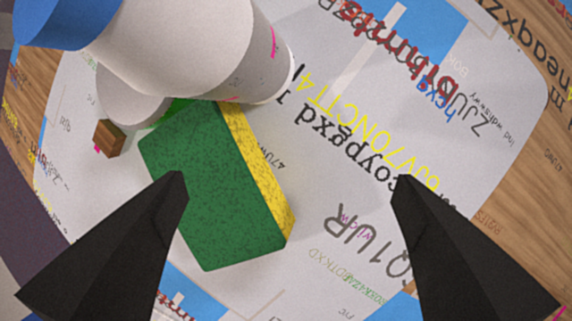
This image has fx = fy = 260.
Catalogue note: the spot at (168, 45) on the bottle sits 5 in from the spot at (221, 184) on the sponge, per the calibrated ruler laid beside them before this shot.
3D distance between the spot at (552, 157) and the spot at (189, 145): 14.2 in.
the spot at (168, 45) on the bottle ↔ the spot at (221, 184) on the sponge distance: 5 in.
